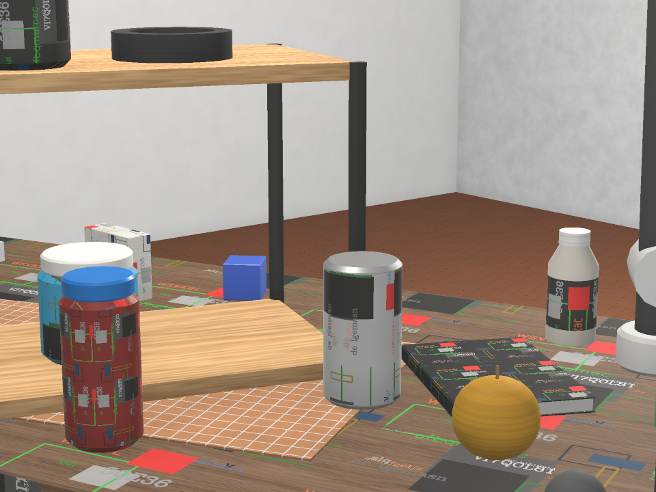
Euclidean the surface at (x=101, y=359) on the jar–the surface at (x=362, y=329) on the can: 21.9 cm.
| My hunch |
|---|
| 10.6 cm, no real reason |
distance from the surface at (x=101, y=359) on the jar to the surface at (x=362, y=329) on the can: 21.9 cm.
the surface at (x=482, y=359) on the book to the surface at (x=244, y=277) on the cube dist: 34.3 cm.
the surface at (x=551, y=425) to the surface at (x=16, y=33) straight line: 52.9 cm.
